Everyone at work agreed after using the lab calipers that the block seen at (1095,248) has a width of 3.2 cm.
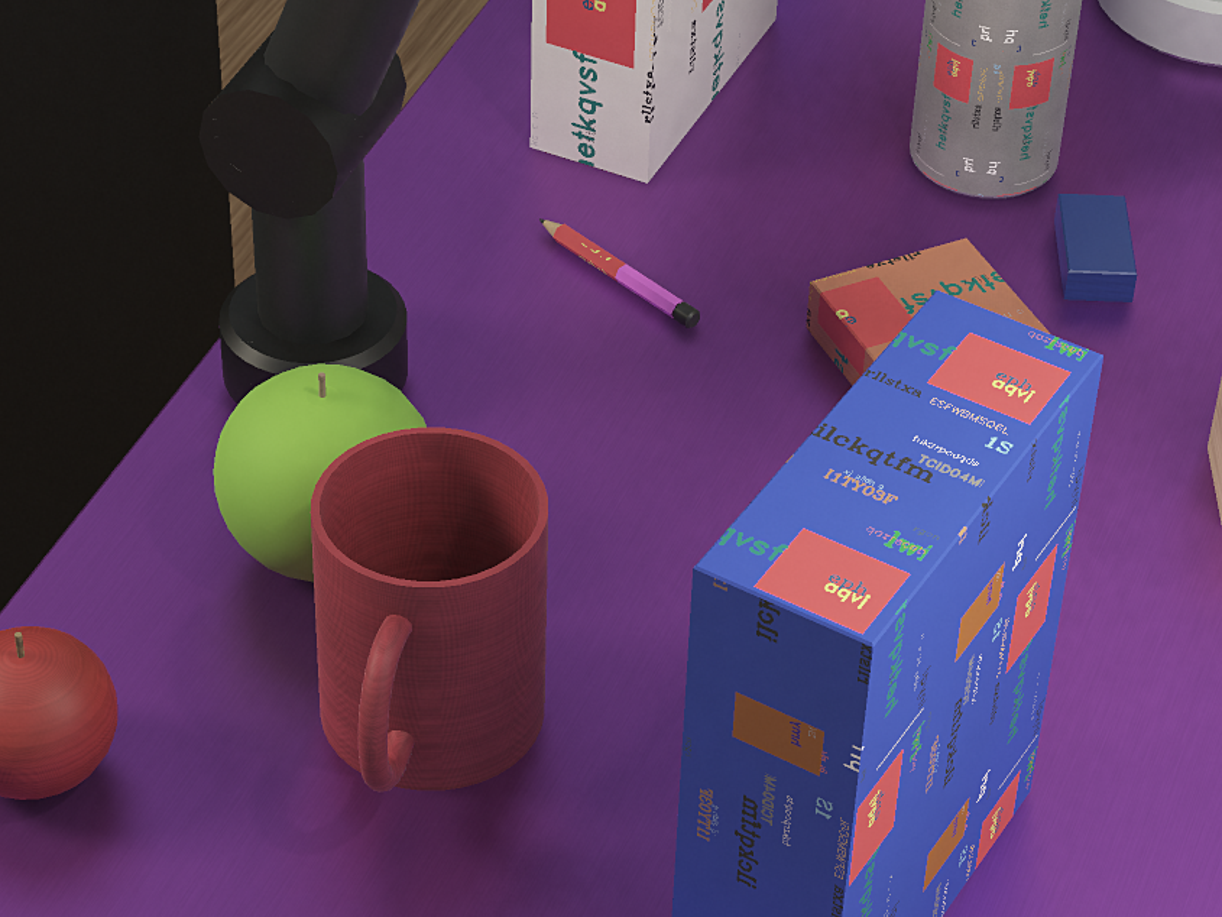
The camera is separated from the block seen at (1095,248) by 136.1 cm.
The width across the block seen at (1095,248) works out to 3.2 cm.
